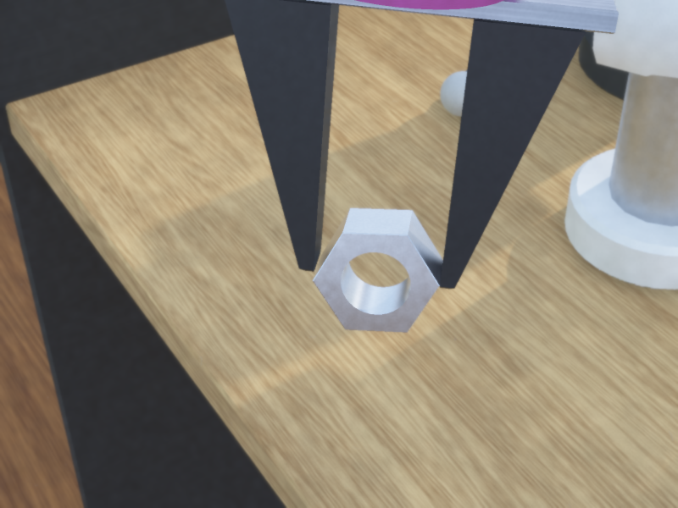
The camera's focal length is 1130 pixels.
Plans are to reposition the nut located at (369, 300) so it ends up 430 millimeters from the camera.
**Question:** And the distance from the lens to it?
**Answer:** ~339 millimeters

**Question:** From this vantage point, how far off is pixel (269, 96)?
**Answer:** ~306 millimeters

